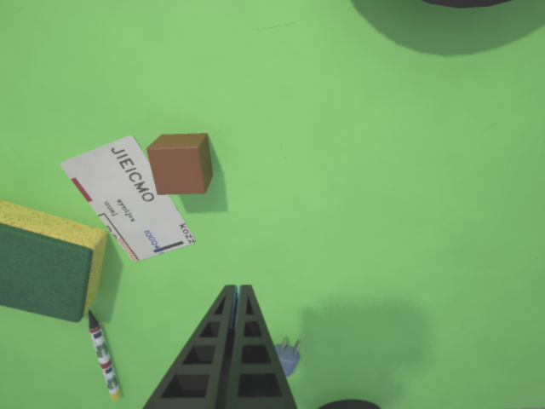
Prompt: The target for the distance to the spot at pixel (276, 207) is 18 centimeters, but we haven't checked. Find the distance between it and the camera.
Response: ~20.7 centimeters

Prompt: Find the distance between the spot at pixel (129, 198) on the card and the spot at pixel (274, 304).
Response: ~14.4 centimeters

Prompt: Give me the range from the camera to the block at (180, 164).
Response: ~16 centimeters

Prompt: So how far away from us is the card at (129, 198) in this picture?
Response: ~20 centimeters

